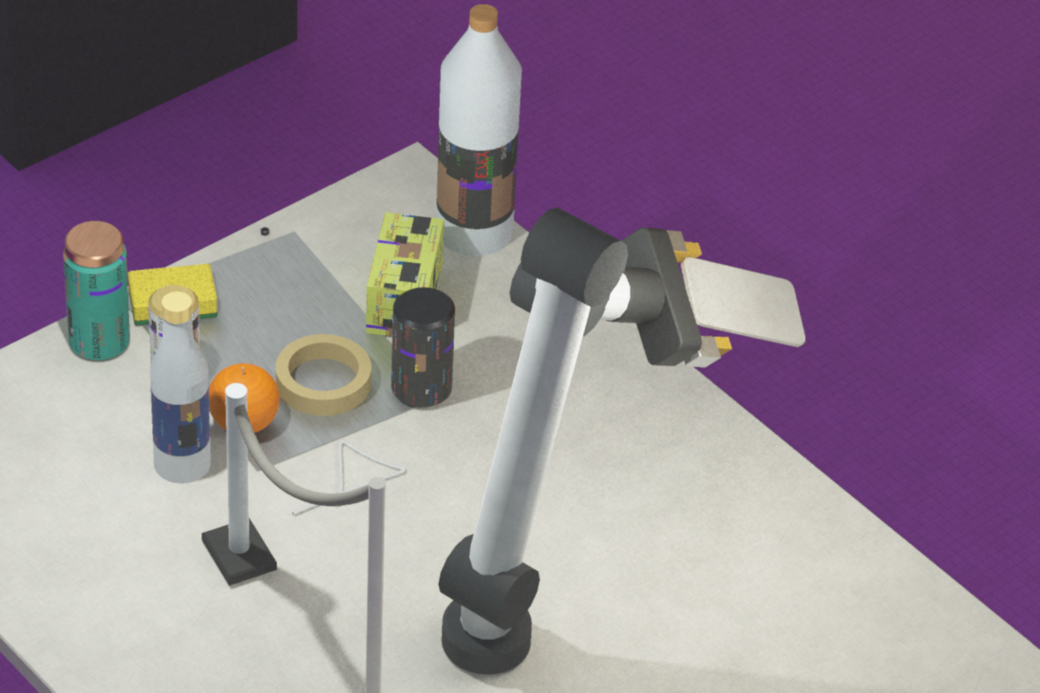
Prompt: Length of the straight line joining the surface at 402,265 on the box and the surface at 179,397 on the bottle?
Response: 0.35 meters

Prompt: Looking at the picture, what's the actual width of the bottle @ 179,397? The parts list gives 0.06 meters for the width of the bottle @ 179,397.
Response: 0.06 meters

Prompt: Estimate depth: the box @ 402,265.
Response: 3.97 meters

